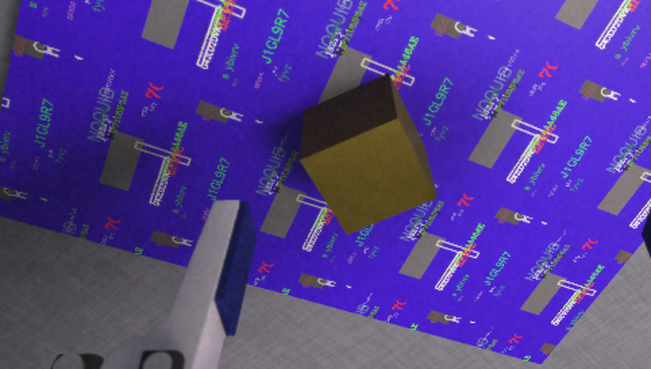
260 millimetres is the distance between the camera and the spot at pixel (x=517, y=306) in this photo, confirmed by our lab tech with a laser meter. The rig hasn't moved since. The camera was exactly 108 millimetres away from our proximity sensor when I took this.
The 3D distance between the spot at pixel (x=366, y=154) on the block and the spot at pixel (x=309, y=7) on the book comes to 48 millimetres.
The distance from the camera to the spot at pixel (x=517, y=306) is 260 millimetres.
